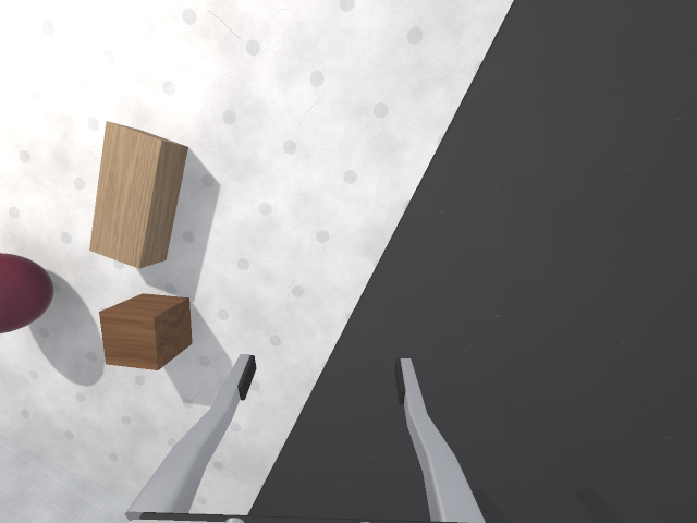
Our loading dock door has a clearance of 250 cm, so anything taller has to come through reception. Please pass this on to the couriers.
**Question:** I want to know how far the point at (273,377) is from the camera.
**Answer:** 28.4 cm

